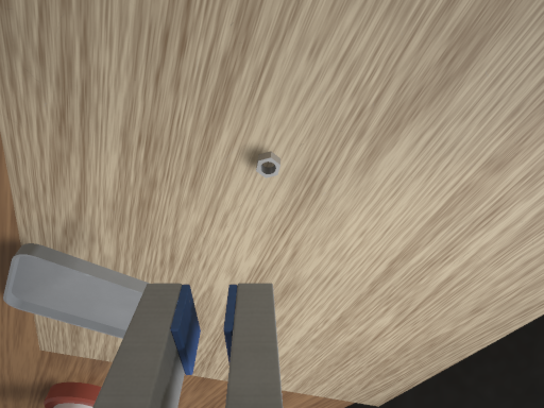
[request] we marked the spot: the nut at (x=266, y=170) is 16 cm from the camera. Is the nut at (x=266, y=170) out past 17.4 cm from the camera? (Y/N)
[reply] N
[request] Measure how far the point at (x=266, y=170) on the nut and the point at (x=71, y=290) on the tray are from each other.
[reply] The distance from the point at (x=266, y=170) on the nut to the point at (x=71, y=290) on the tray is 17.1 cm.
